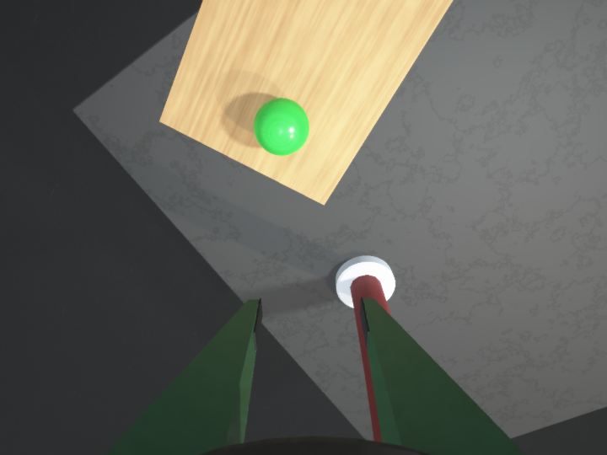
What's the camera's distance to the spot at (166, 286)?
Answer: 144.8 centimetres.
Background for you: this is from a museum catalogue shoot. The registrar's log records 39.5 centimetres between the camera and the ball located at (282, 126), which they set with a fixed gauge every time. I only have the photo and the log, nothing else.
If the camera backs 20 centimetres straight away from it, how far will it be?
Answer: 59.5 centimetres.
